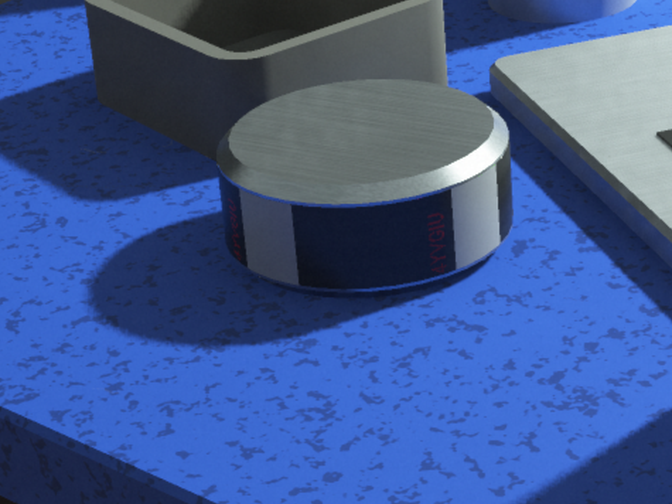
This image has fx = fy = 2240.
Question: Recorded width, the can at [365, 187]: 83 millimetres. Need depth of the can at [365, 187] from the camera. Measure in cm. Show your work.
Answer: Actual size = 8.3 cm (your figure)
Opposite edges: (221, 200), (511, 176)
Size in pixels = sqrt((511 - 221)^2 + (200 - 176)^2) = 291 px
Depth = focal length * actual size / size in pixels = 2240 * 8.3 / 291 = 63.9 cm
